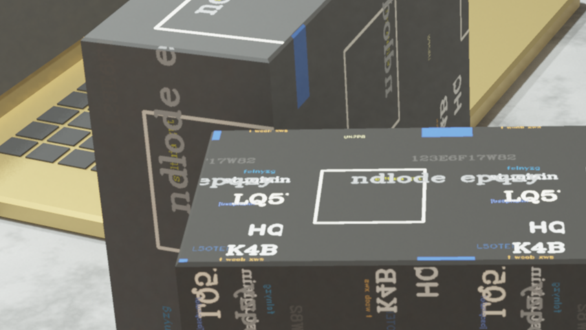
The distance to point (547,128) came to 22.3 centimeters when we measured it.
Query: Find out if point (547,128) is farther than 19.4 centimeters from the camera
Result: yes
